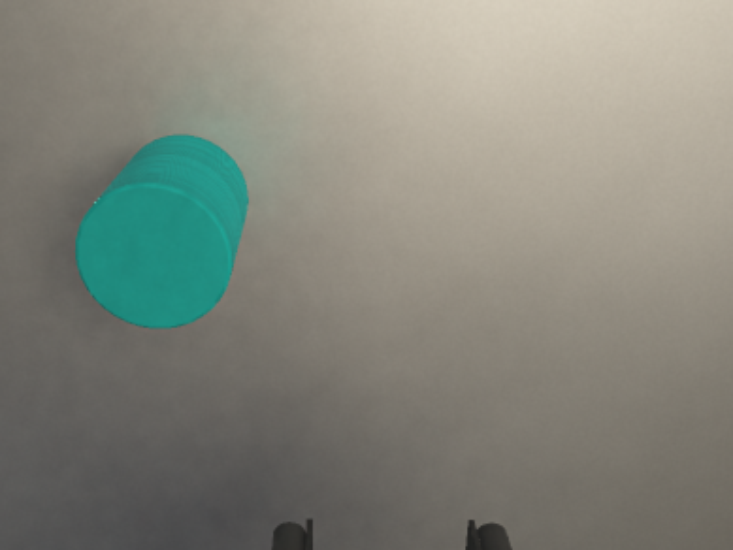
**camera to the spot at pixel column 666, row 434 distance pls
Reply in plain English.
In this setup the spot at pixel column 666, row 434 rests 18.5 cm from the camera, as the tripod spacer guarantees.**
The spot at pixel column 666, row 434 has a depth from the camera of 18.5 cm.

